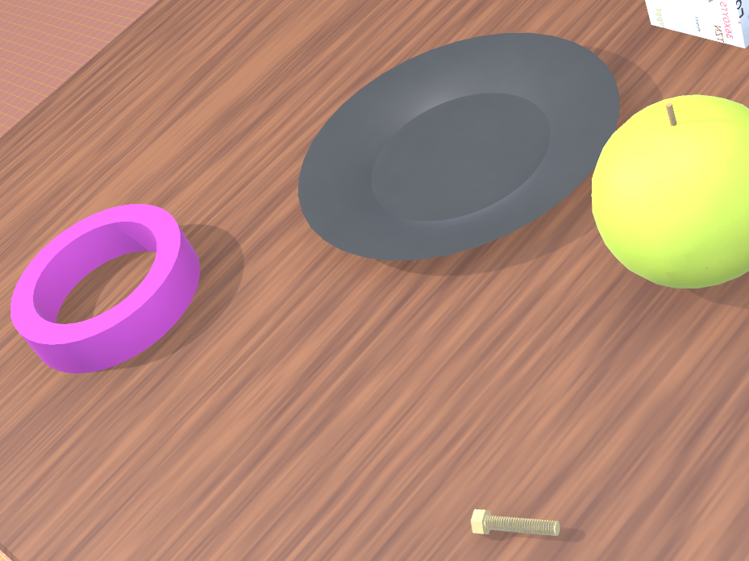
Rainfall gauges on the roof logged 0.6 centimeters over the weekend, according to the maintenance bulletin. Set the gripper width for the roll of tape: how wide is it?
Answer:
10 centimeters
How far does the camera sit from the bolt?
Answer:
48.1 centimeters
